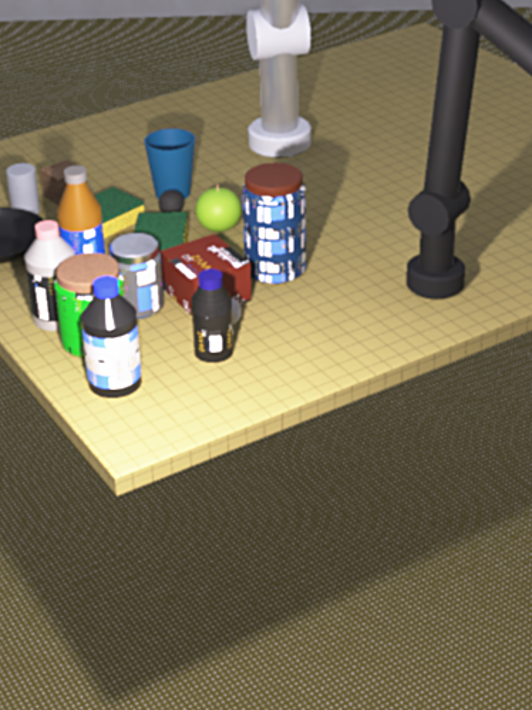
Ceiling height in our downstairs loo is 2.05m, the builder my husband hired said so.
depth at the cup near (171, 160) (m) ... 2.08
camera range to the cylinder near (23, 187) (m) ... 2.06
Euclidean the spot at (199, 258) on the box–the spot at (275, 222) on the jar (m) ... 0.11
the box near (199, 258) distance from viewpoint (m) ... 1.86
